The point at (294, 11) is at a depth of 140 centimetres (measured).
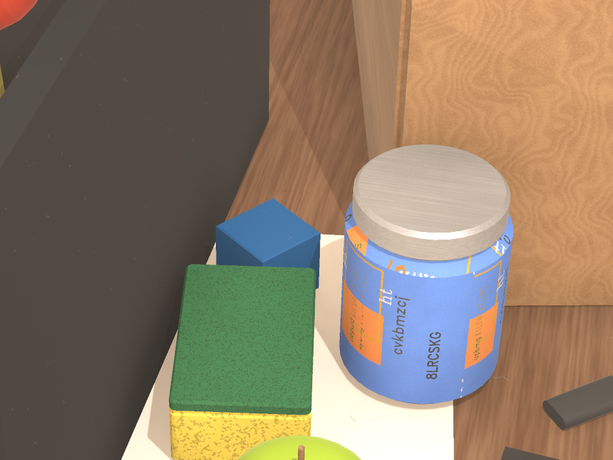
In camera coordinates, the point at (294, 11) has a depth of 140 centimetres.
